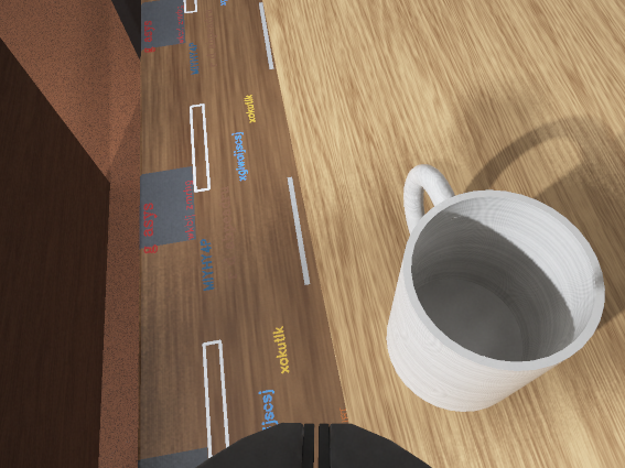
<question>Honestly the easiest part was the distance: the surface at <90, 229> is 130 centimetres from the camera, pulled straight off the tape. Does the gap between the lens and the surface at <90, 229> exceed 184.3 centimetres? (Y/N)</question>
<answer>N</answer>
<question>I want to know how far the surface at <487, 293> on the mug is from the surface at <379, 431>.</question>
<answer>11 centimetres</answer>
